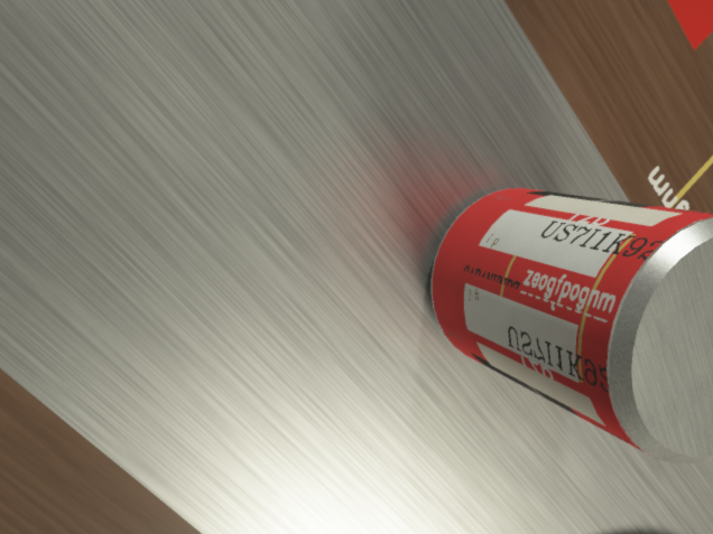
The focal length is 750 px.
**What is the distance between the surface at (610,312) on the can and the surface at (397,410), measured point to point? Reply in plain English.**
The straight-line distance between the surface at (610,312) on the can and the surface at (397,410) is 12.2 cm.

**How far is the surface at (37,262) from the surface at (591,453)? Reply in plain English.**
Measured point to point, the surface at (37,262) and the surface at (591,453) are 25.5 cm apart.

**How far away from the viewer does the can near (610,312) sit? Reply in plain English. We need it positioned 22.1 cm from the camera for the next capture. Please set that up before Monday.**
Relative to the camera, the can near (610,312) sits at a depth of 20.4 cm.

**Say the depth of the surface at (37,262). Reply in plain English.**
The camera sees the surface at (37,262) at a depth of 24.1 cm.

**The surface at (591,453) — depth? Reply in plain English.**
The camera sees the surface at (591,453) at a depth of 34.9 cm.

